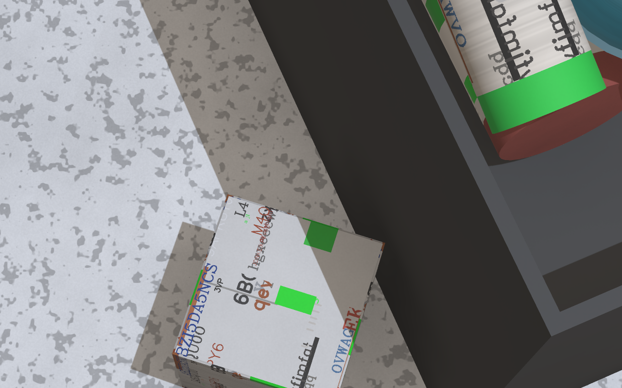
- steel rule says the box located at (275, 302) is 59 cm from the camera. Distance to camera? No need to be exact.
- 59 cm
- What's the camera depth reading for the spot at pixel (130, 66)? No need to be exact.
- approx. 70 cm
